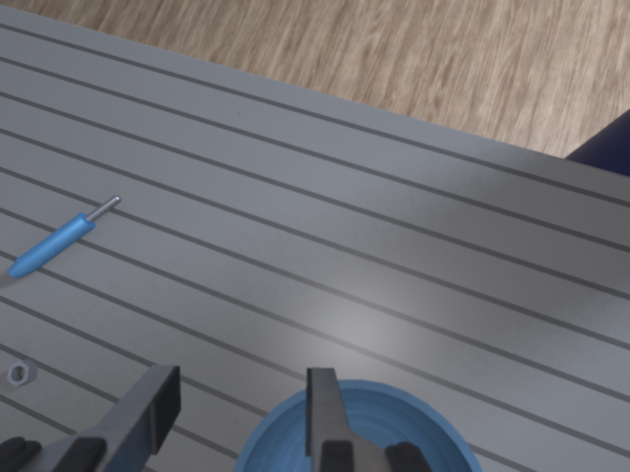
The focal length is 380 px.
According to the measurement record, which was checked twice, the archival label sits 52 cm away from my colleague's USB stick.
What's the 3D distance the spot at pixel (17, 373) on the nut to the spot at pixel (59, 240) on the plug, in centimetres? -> 6.1
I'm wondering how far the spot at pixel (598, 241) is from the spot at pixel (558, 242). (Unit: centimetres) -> 1.6
